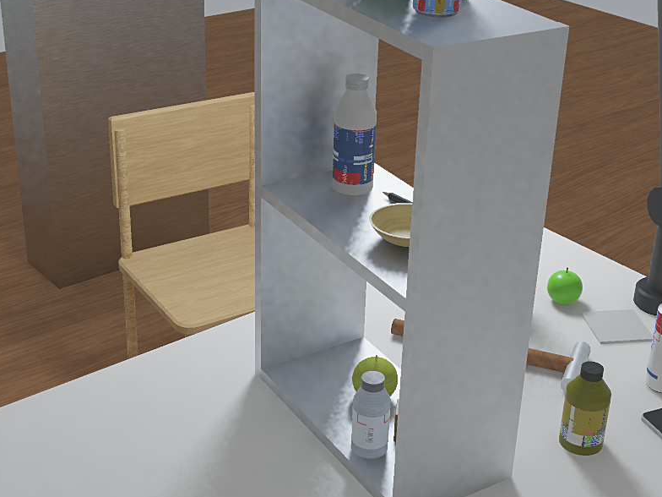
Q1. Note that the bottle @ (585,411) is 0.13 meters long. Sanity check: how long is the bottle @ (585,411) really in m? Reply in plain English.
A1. 0.13 meters end to end.

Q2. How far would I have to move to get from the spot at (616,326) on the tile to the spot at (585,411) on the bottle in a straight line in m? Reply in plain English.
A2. Straight line: 0.36 meters.

